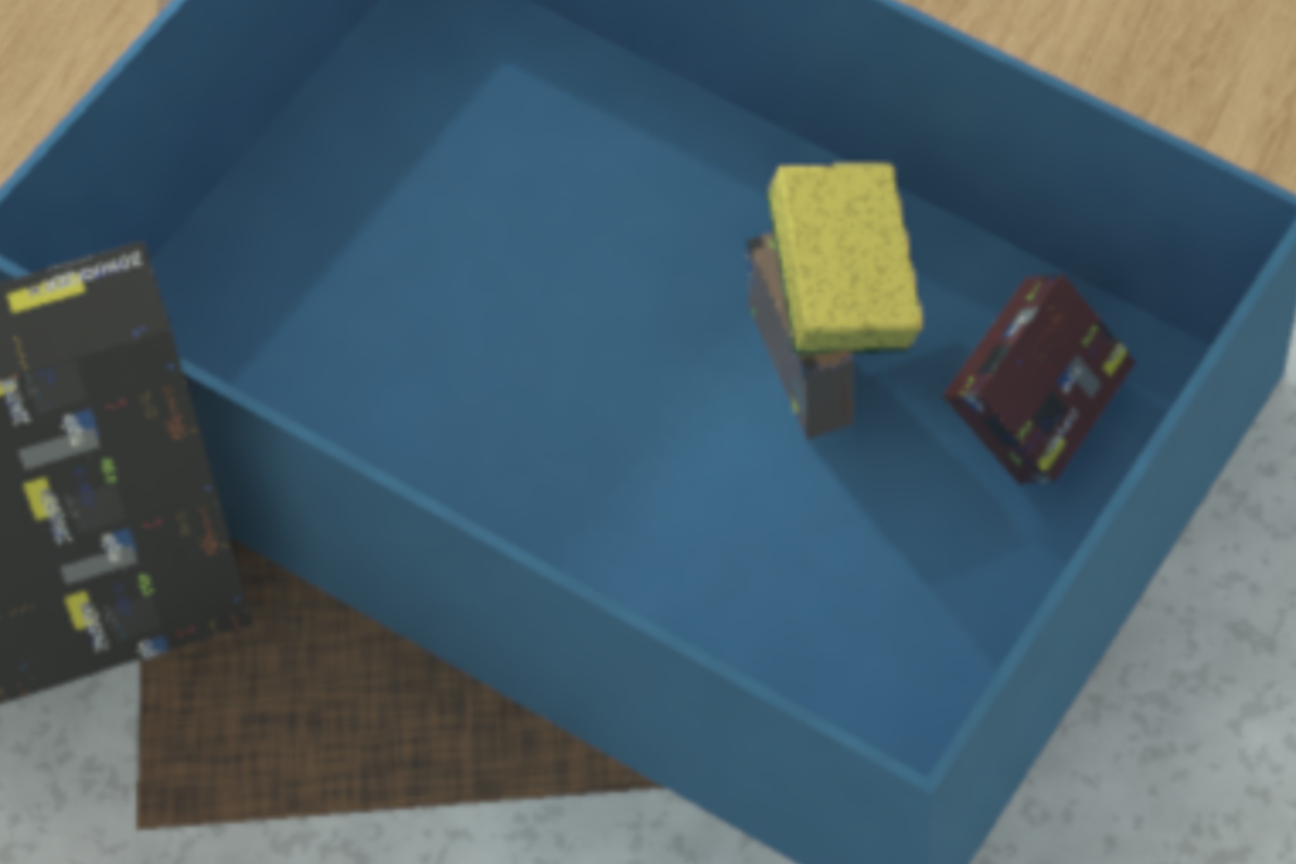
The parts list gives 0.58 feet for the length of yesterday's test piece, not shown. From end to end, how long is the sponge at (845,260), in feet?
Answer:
0.3
